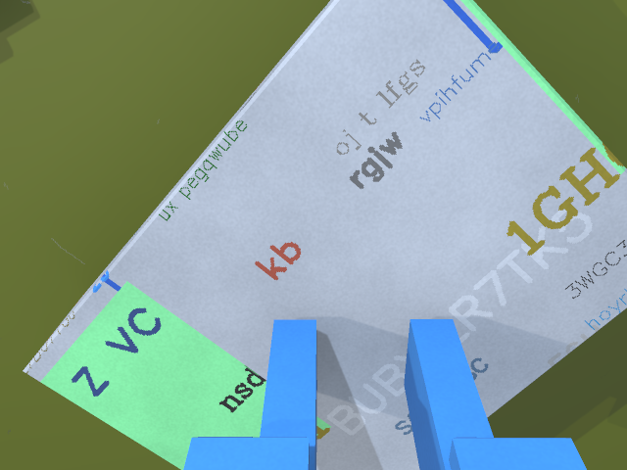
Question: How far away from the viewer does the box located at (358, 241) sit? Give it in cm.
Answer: 12.8 centimetres

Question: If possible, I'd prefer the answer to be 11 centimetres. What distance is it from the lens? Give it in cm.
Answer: 12.8 centimetres

